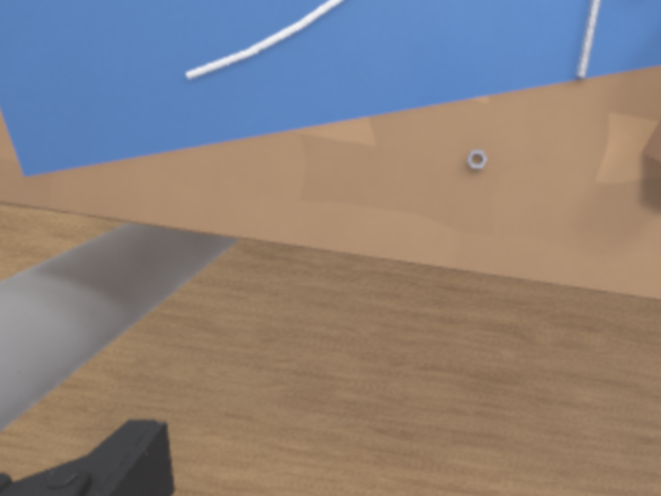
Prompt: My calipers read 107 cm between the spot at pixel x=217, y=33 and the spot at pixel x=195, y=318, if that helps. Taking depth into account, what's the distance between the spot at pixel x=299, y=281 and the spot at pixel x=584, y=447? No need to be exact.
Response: I get 79 cm.

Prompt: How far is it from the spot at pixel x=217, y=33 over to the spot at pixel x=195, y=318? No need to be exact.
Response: 107 cm

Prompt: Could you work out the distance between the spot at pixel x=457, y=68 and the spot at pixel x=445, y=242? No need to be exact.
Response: Straight line: 13 cm.

